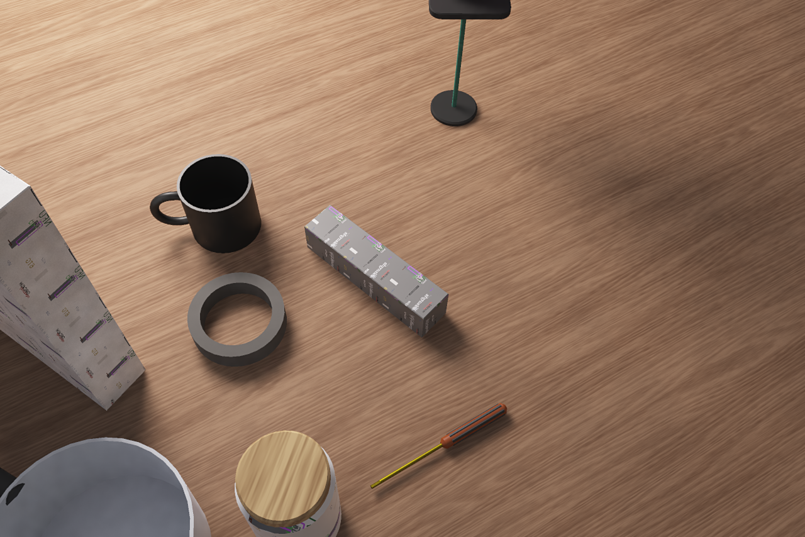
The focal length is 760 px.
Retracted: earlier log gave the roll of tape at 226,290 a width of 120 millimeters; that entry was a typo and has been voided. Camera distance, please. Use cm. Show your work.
Actual size ≈ 10.1 cm
Endpoints: (193, 339), (282, 299)
Size in the image = √((282 - 193)² + (339 - 299)²) = 98 px
Depth = focal length · actual size / size in the image = 760 · 10.1 / 98 = 78.3 cm
